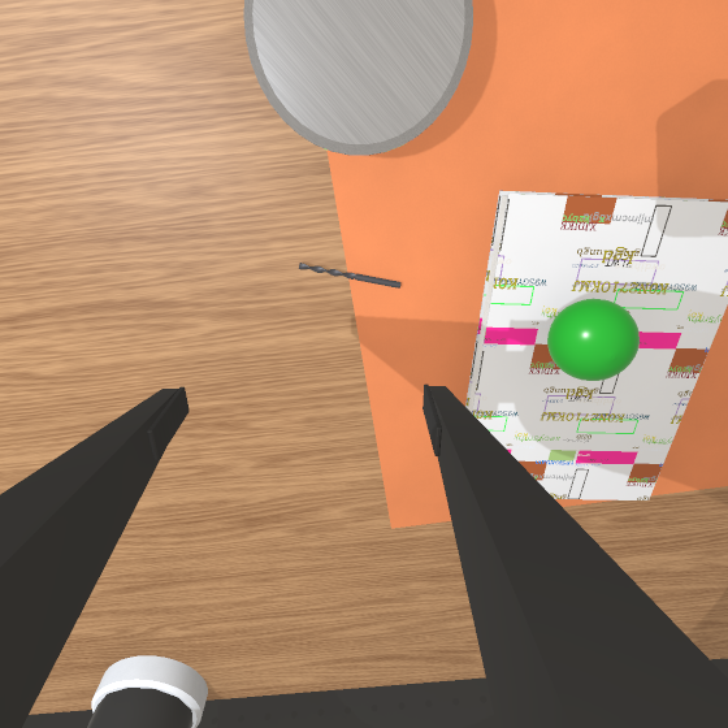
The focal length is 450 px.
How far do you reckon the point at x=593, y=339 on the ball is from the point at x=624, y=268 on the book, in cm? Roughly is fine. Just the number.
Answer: 5
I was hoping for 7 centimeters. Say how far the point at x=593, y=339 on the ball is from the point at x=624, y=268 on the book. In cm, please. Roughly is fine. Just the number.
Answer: 5
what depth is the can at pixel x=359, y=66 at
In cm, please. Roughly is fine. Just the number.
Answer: 17
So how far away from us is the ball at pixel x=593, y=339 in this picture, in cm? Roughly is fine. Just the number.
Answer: 20
